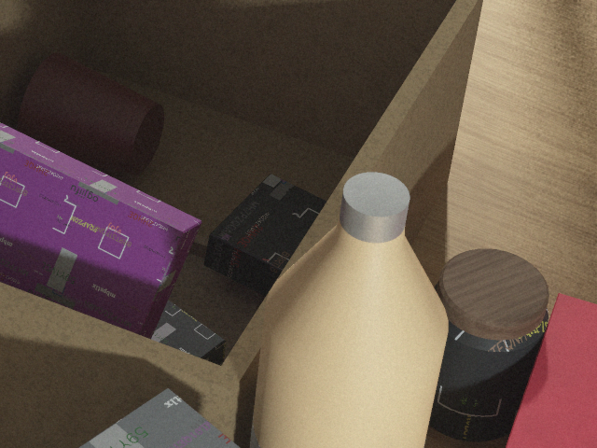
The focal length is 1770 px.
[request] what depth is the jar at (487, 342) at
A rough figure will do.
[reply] 104 cm
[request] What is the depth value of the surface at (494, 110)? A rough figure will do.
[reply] 135 cm
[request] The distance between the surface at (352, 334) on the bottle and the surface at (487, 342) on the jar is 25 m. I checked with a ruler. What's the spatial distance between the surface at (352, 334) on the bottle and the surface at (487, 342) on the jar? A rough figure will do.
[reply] It looks closer to 25 cm, so I'd double-check that 25 m.
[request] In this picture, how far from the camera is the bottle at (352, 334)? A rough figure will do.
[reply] 80 cm
